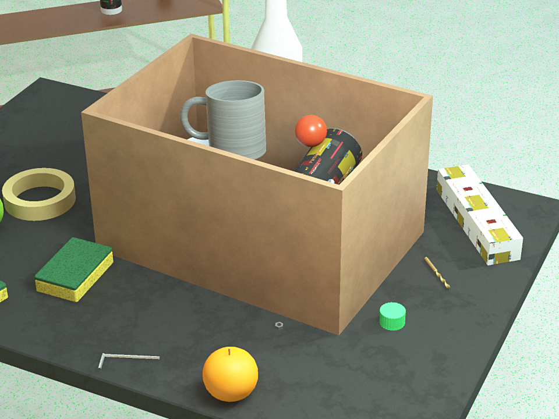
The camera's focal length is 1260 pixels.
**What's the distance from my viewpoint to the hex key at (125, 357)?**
5.1 feet

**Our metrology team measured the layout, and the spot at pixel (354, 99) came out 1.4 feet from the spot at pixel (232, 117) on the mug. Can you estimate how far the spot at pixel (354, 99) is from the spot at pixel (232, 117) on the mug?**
1.4 feet

